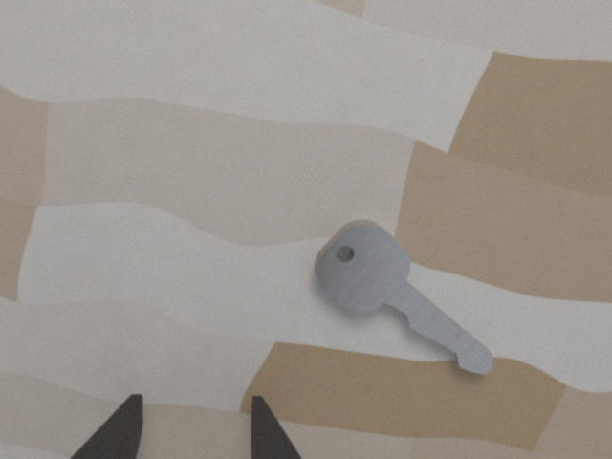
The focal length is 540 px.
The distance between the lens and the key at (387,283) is 12.3 centimetres.
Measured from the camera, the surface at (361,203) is 12 centimetres away.
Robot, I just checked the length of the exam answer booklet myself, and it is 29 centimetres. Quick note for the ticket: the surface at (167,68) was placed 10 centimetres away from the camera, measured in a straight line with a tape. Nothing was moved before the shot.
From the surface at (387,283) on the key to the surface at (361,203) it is 1.8 centimetres.
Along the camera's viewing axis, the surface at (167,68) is 10 centimetres out.
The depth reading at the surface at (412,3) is 10.1 centimetres.
